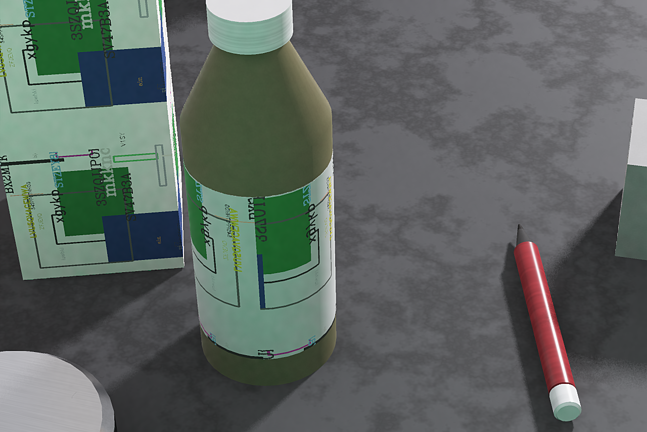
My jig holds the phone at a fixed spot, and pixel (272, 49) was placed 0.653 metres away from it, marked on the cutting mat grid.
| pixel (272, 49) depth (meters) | 0.653 |
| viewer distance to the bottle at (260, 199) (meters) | 0.681 |
